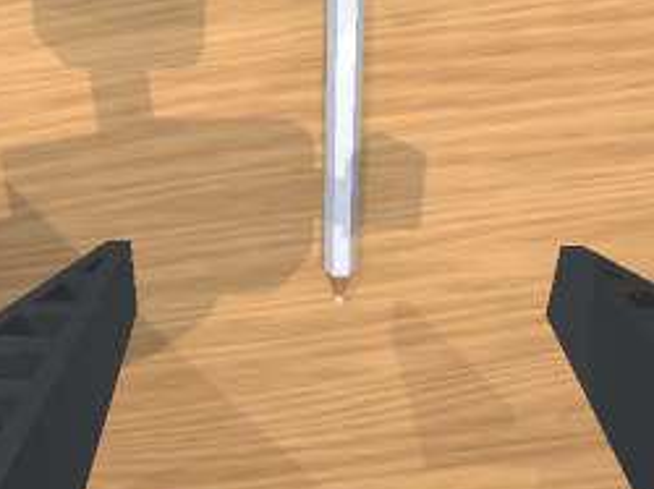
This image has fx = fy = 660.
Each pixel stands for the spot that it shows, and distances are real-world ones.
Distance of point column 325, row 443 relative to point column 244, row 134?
0.136 metres
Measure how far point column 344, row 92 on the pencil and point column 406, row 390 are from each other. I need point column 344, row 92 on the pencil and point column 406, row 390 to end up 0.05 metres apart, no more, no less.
0.126 metres
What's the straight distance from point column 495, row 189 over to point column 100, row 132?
0.131 metres
